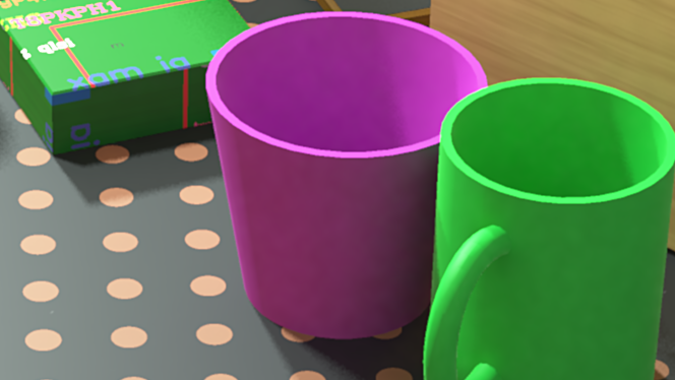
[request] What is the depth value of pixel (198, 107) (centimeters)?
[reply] Pixel (198, 107) sits about 120.8 cm away.
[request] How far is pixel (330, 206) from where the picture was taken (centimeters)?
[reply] It's 106.5 cm away.
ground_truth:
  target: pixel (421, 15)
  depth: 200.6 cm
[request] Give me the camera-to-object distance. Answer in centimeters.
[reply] The camera is 200.6 cm from pixel (421, 15).
